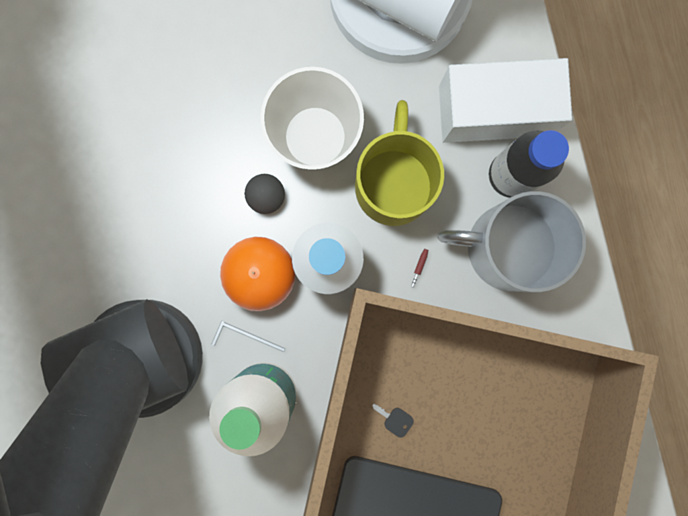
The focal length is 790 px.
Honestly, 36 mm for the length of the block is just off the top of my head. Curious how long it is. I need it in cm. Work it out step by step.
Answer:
Depth ~ 73.1 cm
Opposite edges: (440, 104), (569, 96)
Span in pixels = sqrt((569 - 440)**2 + (104 - 96)**2) = 129 px
Physical span = depth * span in pixels / focal length = 73.1 * 129 / 790 = 11.9 cm
